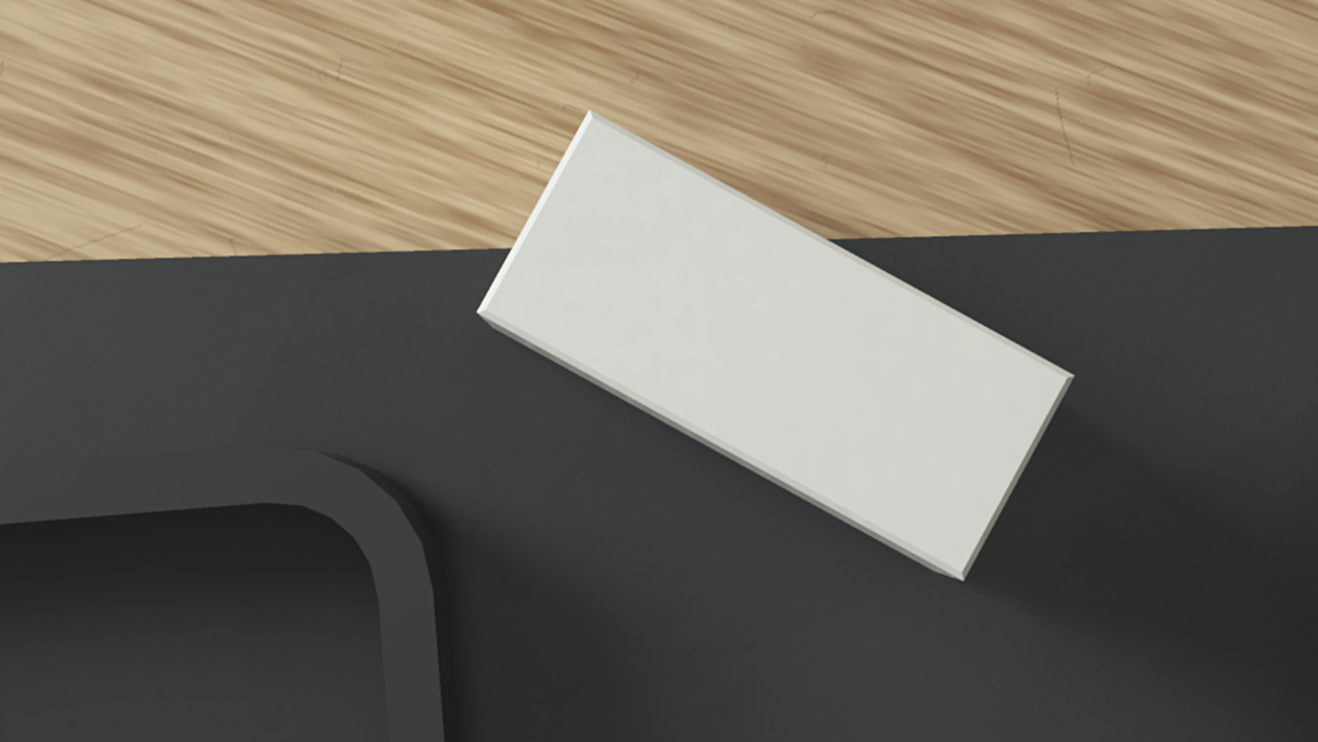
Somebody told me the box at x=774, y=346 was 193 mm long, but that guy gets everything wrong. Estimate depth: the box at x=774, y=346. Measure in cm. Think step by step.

True size ≈ 6.9 cm
Edges: (532, 214), (1017, 480)
Apparent size = √((1017 − 532)² + (480 − 214)²) = 553 px
Focal length ≈ 2210 px
Depth = focal length × true size / apparent size = 2210 × 6.9 / 553 = 27.6 cm
